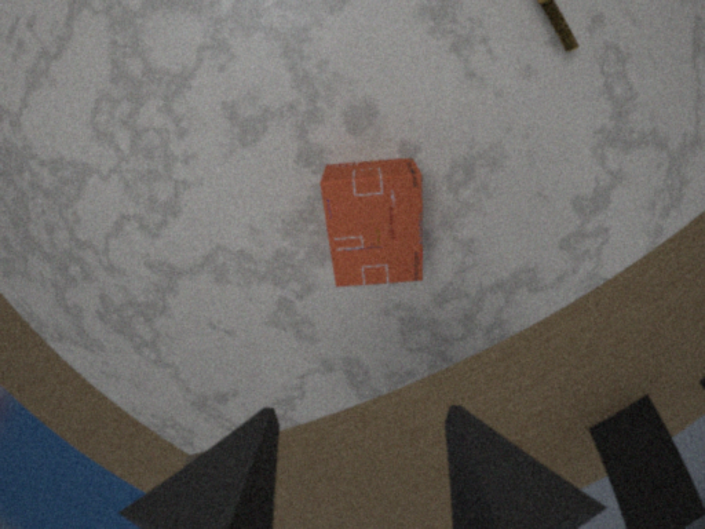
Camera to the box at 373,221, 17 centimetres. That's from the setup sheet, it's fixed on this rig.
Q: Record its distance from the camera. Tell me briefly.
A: It's 17 centimetres.
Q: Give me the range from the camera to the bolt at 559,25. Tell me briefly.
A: That's 12.9 centimetres.
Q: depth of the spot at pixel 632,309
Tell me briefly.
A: It's 131.8 centimetres away.
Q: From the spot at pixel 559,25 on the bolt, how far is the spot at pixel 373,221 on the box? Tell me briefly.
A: It comes to 15.3 centimetres.
